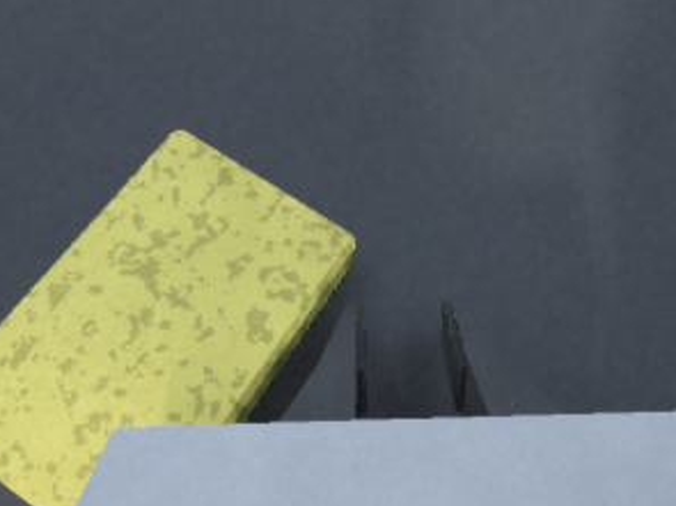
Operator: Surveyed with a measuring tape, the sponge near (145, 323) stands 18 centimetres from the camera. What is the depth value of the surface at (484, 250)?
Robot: 22.5 centimetres
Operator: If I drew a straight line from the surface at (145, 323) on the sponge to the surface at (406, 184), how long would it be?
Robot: 11.9 centimetres
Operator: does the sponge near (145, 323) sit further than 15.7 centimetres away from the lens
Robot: yep
